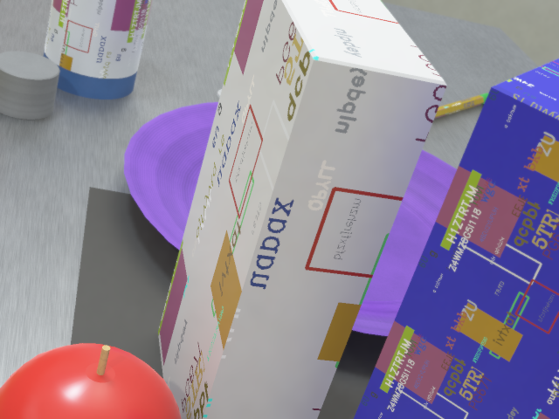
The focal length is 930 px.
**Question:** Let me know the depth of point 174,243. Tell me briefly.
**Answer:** 0.439 m.

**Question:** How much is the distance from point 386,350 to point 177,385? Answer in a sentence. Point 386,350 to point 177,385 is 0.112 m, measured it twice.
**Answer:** It comes to 0.112 m.

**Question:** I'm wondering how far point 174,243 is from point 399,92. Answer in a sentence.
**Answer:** I get 0.202 m.

